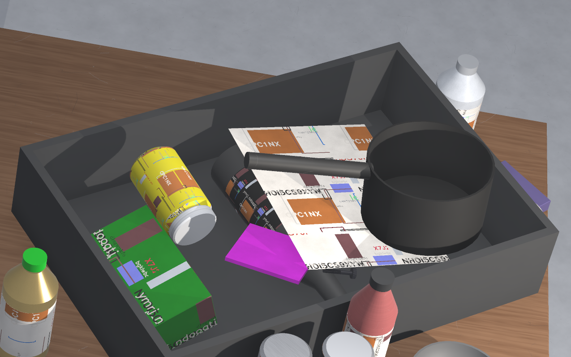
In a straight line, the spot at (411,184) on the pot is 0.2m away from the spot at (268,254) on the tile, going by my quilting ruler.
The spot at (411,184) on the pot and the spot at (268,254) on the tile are 0.2m apart.
